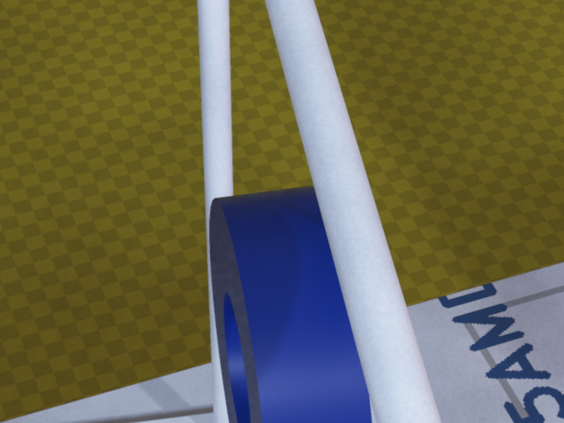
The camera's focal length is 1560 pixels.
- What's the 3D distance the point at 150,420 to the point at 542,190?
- The distance is about 1.235 metres.
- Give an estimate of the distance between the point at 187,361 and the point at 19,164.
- My estimate is 0.366 metres.
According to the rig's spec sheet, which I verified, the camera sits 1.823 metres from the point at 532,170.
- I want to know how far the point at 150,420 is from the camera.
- Depth: 0.62 metres.
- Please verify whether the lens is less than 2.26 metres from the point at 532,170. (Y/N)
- Y
